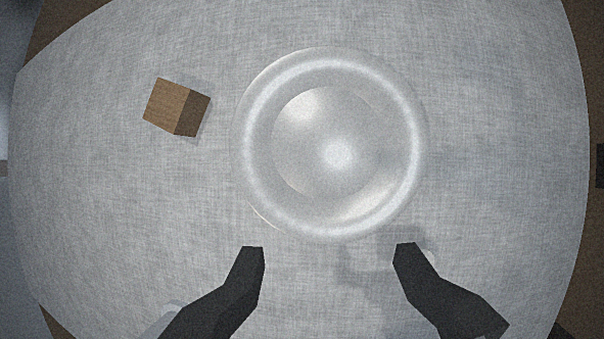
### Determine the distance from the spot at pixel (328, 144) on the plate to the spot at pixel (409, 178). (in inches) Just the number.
4

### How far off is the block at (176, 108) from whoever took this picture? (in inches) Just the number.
11

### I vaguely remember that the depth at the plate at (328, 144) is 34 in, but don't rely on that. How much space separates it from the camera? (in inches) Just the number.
12

